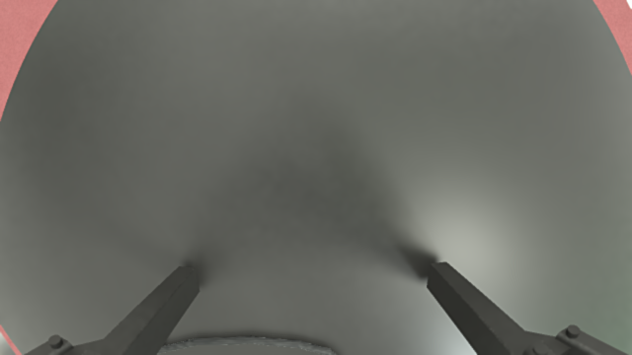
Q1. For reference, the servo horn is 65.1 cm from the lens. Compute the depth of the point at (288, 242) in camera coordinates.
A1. 9.7 cm.

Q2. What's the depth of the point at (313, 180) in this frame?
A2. I'd say 9.5 cm.

